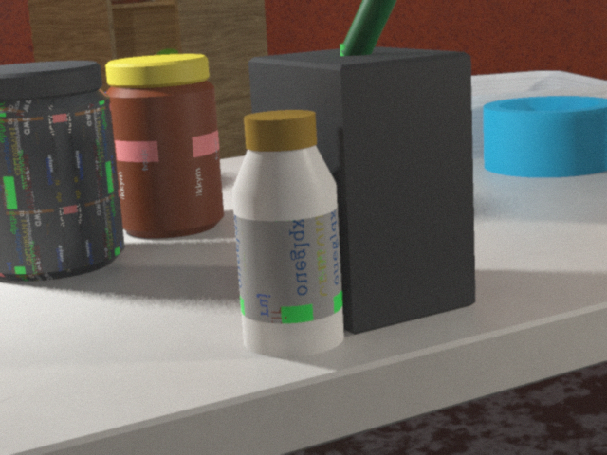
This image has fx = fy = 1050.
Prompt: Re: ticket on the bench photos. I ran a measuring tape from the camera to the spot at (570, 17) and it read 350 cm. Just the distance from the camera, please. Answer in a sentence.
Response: The spot at (570, 17) is at a depth of 350 cm.

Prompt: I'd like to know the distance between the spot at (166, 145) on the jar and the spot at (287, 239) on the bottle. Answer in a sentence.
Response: The segment joining the spot at (166, 145) on the jar and the spot at (287, 239) on the bottle has a length of 20 cm.

